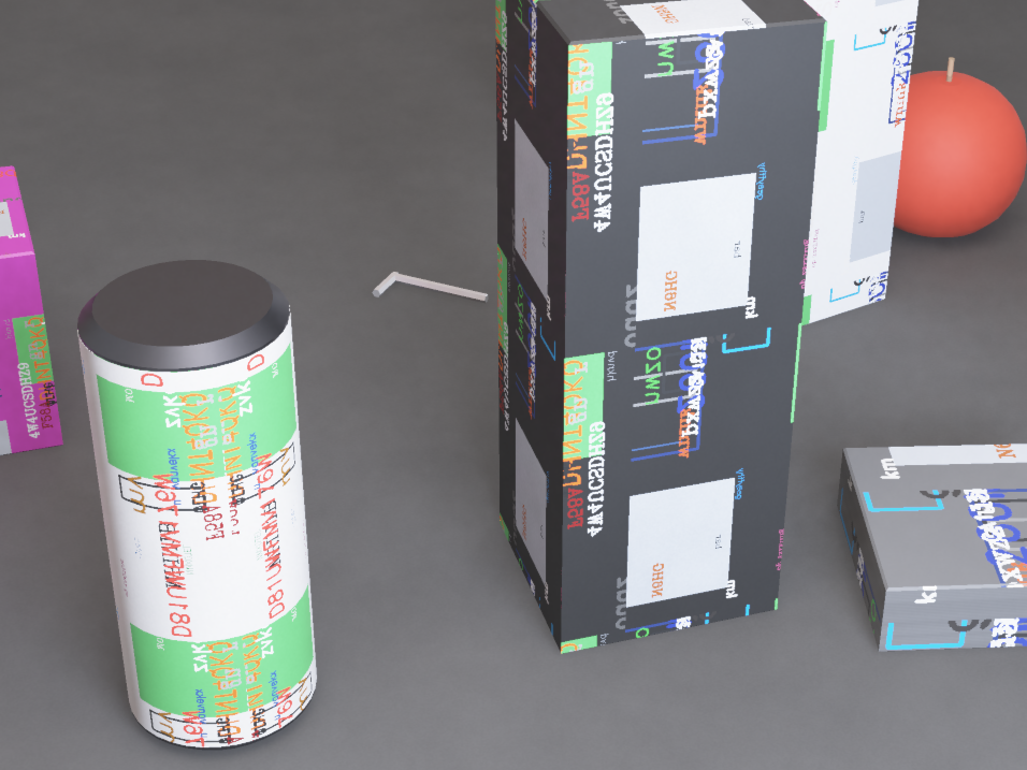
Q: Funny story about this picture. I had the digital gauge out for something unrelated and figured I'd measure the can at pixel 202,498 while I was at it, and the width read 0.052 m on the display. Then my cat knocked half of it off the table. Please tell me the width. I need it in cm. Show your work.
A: Physical size = 5.2 cm (from the question)
Answer: 5.2 cm
